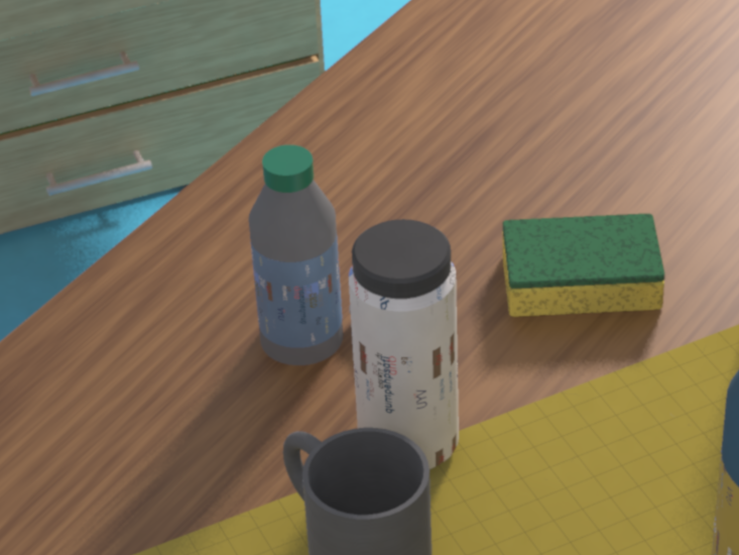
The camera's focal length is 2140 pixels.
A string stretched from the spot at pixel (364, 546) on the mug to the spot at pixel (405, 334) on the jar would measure 12.1 centimeters.
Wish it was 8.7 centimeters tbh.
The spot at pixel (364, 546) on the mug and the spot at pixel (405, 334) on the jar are 12.1 centimeters apart.
